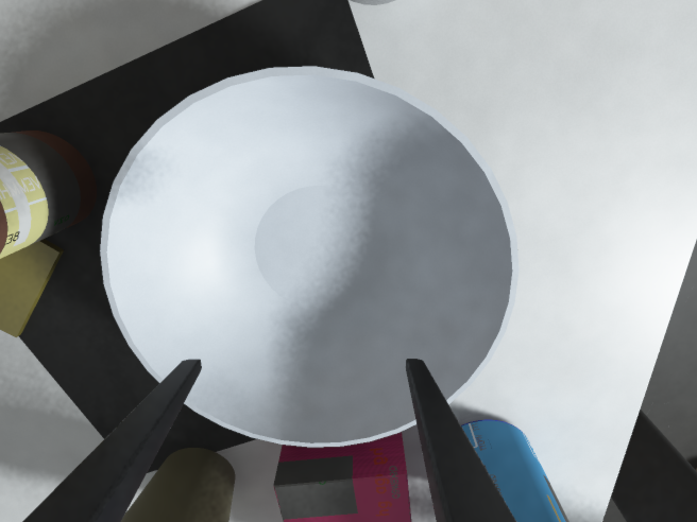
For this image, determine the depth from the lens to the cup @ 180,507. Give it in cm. about 25.8 cm
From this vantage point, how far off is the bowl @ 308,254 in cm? about 24.5 cm
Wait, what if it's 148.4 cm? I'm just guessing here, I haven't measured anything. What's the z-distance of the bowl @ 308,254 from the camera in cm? about 24.5 cm
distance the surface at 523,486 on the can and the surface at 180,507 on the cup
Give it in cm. about 21.3 cm
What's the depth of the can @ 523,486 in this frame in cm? about 24.1 cm
